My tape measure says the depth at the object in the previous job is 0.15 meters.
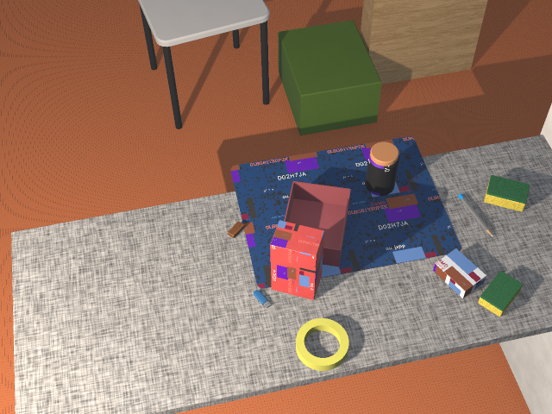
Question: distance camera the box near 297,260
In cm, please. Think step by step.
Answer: Real size ≈ 11.8 cm
Edges: (269, 253), (322, 266)
Apparent size = √((322 - 269)² + (266 - 253)²) = 55 px
Focal length ≈ 780 px
Depth = focal length × real size / apparent size = 780 × 11.8 / 55 = 167.3 cm
